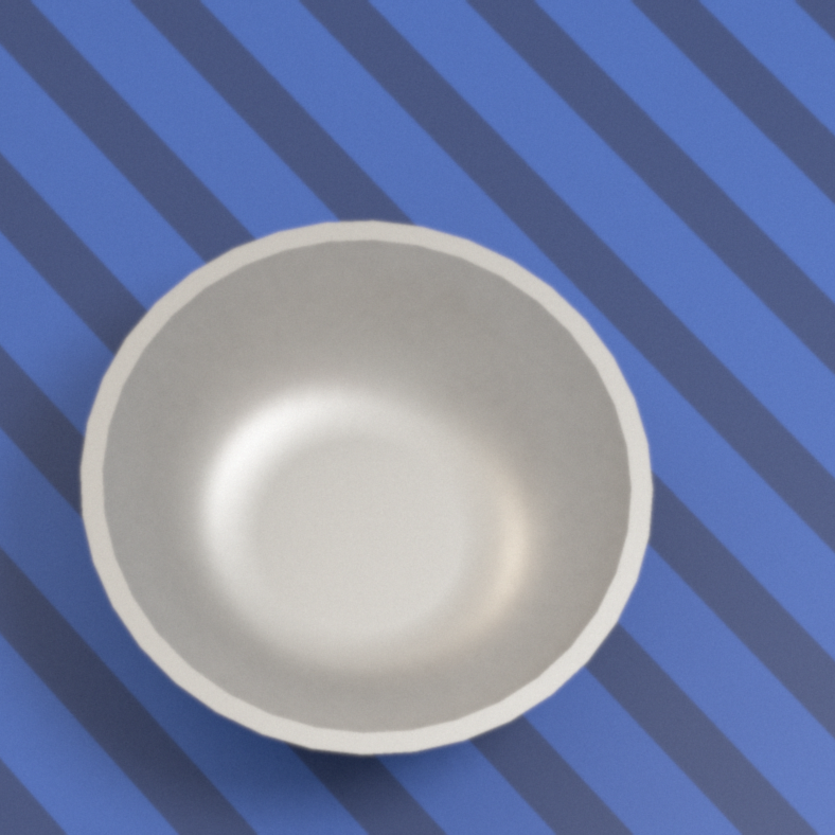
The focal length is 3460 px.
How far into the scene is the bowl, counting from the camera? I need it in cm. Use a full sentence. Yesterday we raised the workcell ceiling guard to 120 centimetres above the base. The bowl sits 51.1 centimetres from the camera.
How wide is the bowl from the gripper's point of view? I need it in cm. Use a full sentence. The physical width of the bowl comes out to 8 centimetres.
